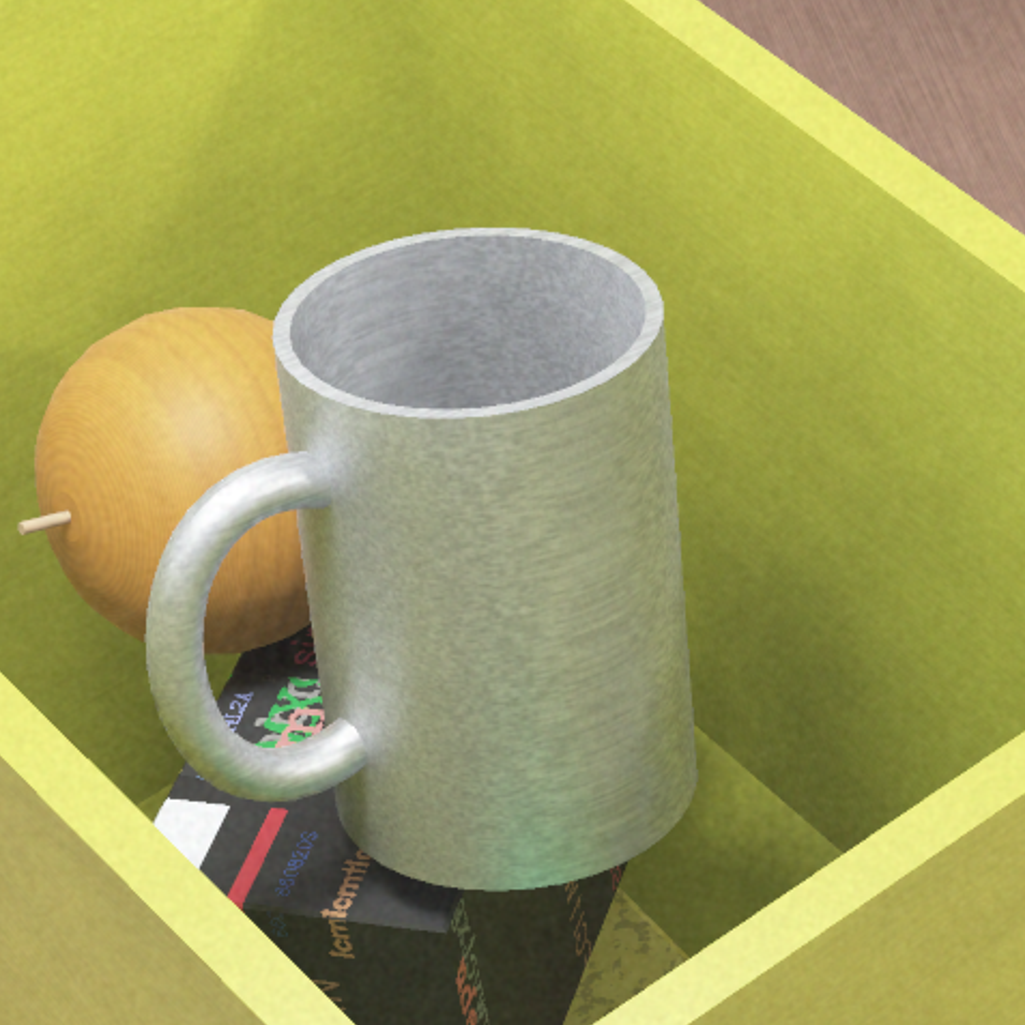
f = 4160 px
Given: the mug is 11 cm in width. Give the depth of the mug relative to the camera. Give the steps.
Actual size ≈ 11.0 cm (your figure)
Endpoints: (153, 583), (679, 545)
Apparent size = sqrt((679 - 153)^2 + (583 - 545)^2) = 527 px
Distance from the camera = focal length * actual size / apparent size = 4160 * 11.0 / 527 = 86.8 cm
